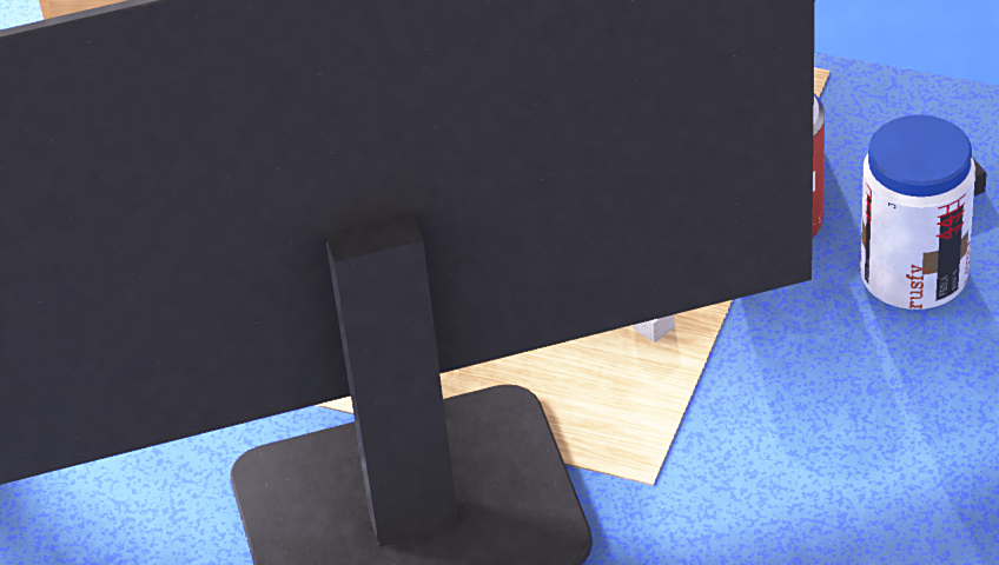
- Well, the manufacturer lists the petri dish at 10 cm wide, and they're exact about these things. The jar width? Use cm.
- about 7 cm
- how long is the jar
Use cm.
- about 14 cm
